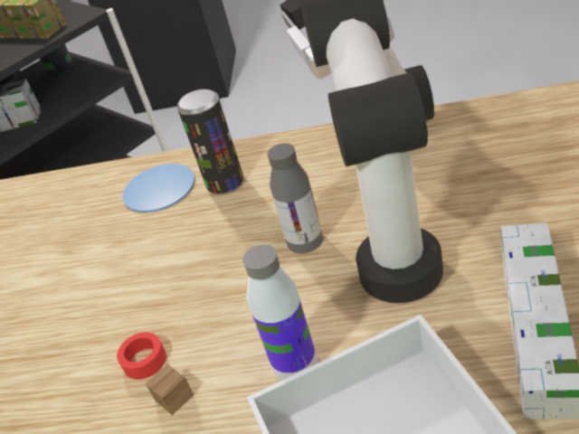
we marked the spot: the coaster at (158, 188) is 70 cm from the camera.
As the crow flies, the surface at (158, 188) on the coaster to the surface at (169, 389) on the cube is 27 cm.
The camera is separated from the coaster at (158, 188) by 70 cm.
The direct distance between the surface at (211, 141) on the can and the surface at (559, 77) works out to 125 cm.
